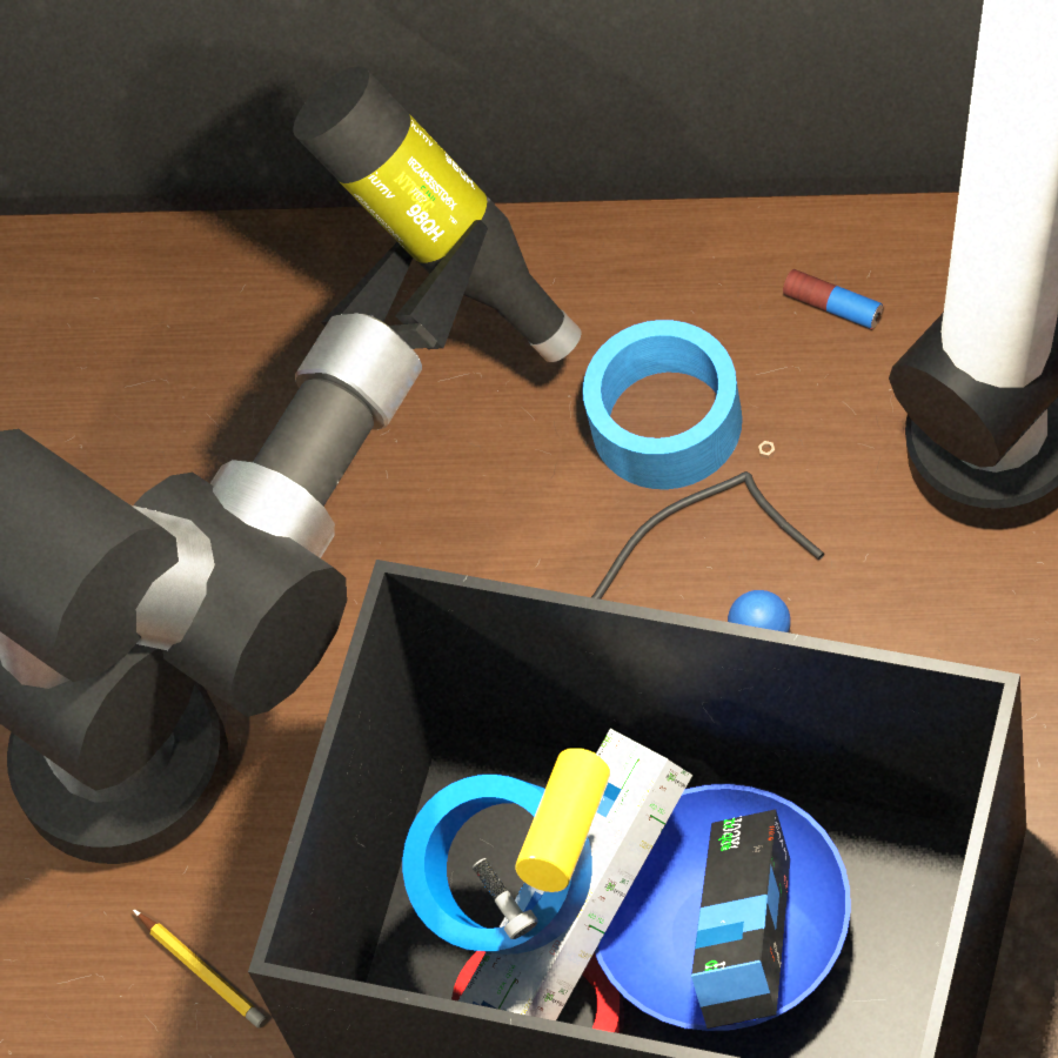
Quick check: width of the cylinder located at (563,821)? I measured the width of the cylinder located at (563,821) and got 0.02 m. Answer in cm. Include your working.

Physical size ≈ 2.0 cm, as given
There's nothing to calculate: the width is 2.0 cm.
